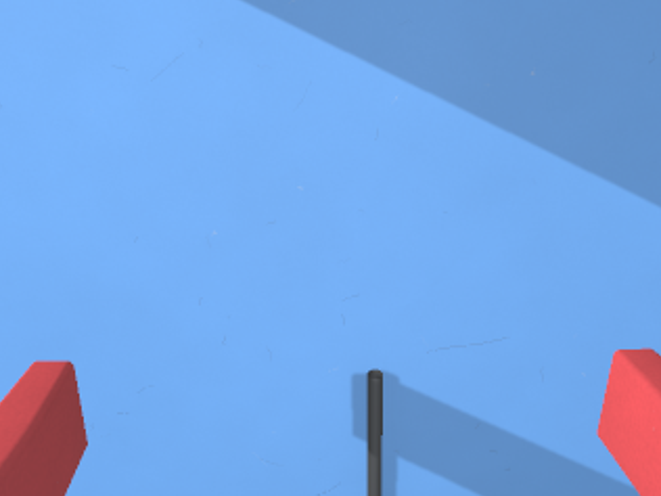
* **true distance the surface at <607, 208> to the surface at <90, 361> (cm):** 15
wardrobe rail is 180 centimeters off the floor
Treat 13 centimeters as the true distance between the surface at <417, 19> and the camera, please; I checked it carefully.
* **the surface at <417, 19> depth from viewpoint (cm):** 13
